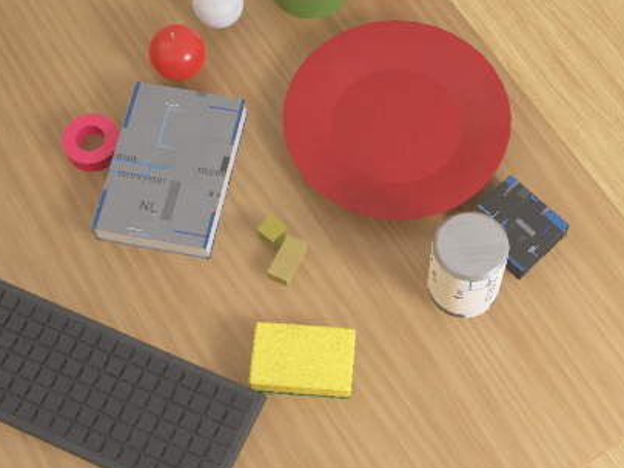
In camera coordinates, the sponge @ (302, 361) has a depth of 47.3 in.
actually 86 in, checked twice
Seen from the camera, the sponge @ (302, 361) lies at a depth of 86 in.
